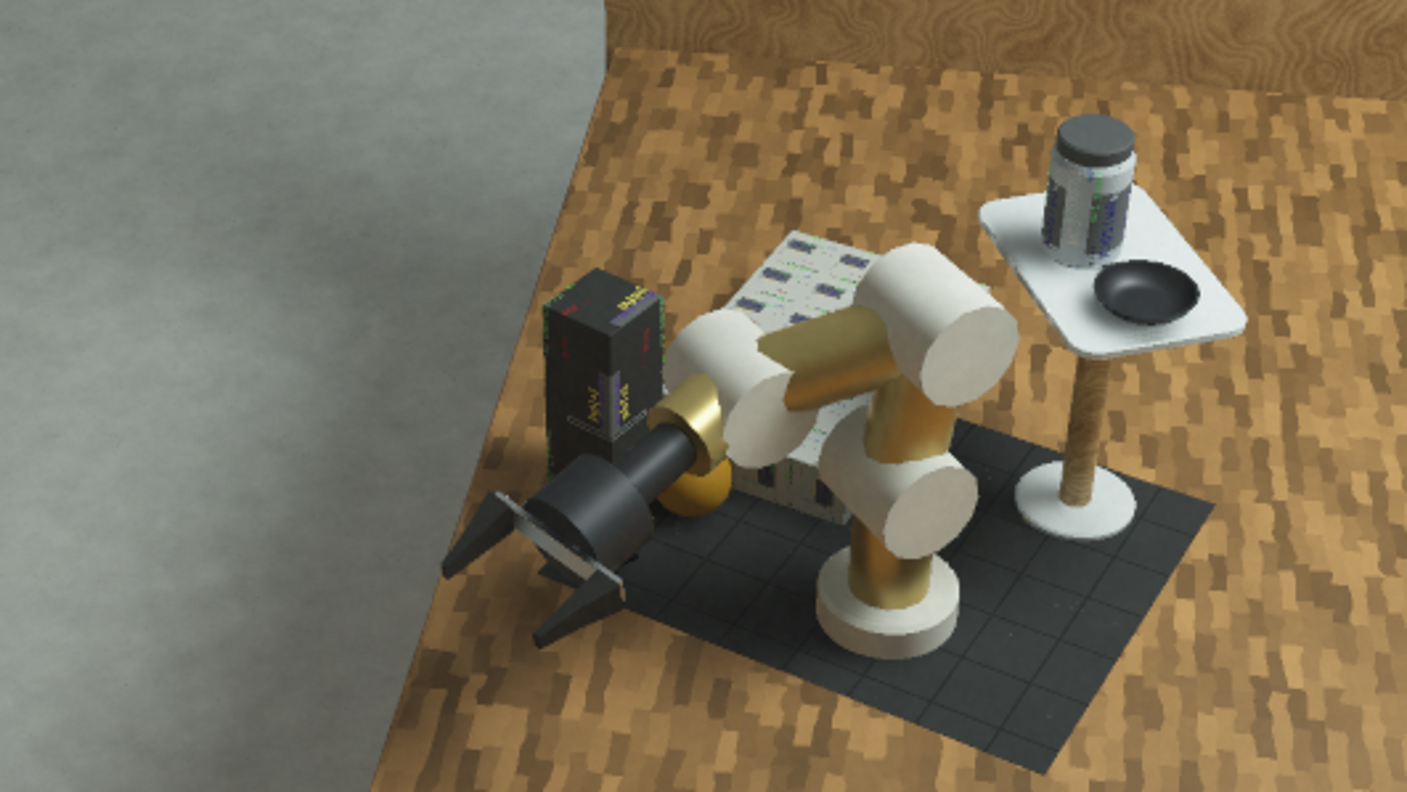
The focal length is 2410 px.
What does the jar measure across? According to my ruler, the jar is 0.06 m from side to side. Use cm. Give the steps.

True span: about 6.0 cm, as given
No estimate is needed, so the answer is 6.0 cm.
